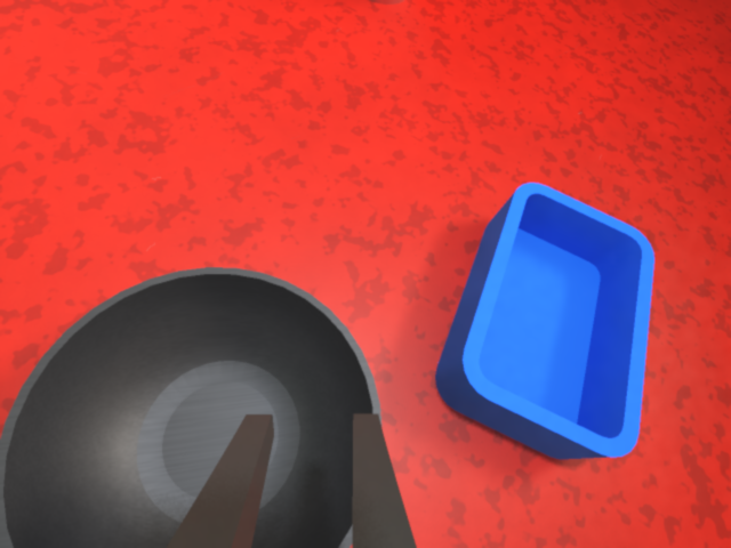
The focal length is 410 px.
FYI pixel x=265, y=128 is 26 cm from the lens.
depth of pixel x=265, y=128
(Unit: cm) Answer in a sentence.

The stated value is 26 cm.

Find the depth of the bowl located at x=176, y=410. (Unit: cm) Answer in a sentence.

The camera is 17.9 cm from the bowl located at x=176, y=410.

